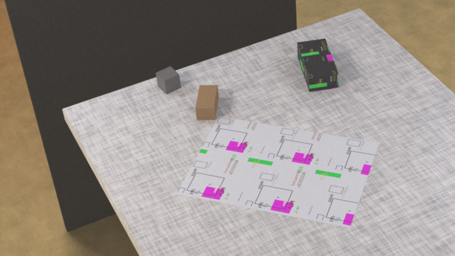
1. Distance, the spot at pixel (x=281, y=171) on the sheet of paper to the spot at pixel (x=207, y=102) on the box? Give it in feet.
About 0.7 ft.
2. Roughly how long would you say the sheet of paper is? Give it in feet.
around 1 ft
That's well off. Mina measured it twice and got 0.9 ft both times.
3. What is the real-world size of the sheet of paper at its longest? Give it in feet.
0.9 ft end to end.
